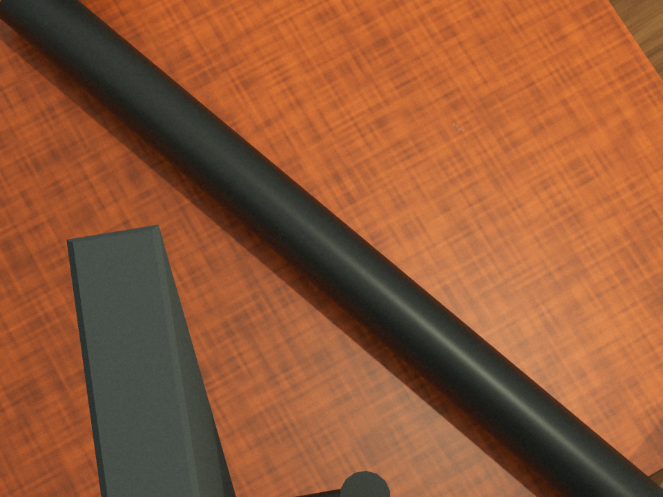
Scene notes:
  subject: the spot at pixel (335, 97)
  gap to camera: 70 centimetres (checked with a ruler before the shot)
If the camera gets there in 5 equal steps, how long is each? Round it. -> It works out to 14 centimetres.
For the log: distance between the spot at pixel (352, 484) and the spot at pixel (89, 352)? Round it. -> I get 14 centimetres.
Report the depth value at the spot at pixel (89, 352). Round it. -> The camera is 27 centimetres from the spot at pixel (89, 352).
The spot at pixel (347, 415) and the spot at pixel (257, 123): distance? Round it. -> It comes to 13 centimetres.
